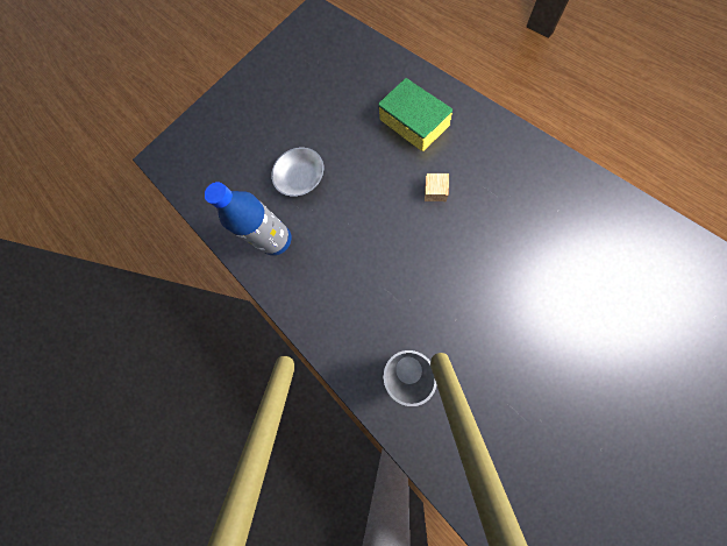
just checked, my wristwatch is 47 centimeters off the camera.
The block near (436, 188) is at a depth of 48 centimeters.
